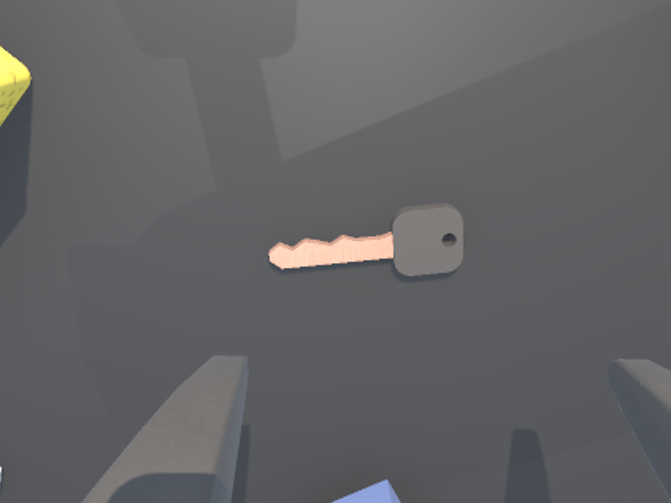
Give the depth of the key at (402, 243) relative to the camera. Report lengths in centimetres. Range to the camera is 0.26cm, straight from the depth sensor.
I think there's been a mix-up: it looks like 16.6cm, not 0.26cm.
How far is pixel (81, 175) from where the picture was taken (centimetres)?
approximately 15.8cm
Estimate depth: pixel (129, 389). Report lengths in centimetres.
approximately 18.3cm
